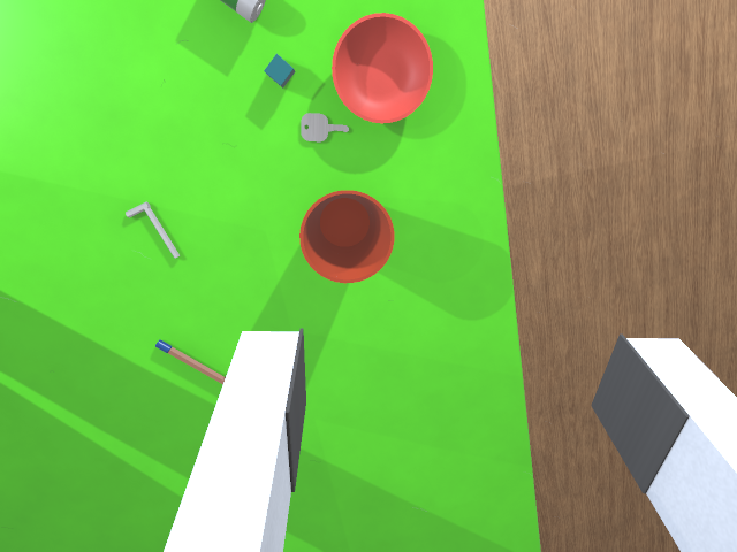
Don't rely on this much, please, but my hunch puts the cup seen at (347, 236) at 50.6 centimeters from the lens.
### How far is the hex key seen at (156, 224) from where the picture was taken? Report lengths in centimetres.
43.7 centimeters

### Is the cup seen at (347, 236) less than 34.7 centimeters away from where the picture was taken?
no

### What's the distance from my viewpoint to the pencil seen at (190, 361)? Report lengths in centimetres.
47.6 centimeters

